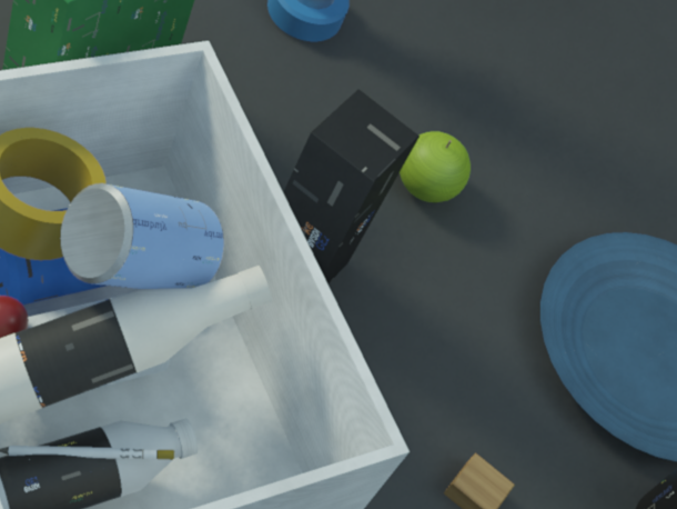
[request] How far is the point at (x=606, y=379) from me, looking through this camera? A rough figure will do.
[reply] 130 cm or so.
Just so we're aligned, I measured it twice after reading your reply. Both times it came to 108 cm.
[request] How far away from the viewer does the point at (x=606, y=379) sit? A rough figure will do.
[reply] That's given as 108 cm.
